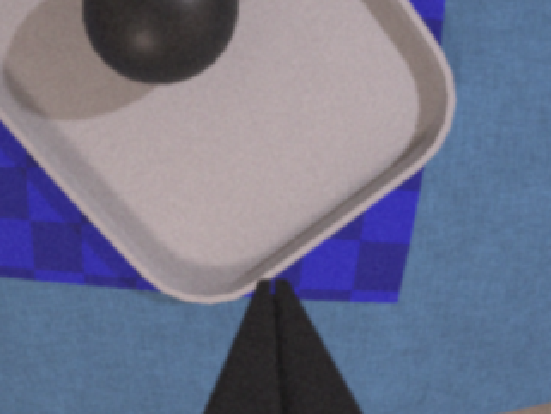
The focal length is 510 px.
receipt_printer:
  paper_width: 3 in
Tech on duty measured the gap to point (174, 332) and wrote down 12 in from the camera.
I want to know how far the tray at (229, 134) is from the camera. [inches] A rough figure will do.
10

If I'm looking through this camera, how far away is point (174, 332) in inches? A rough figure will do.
12

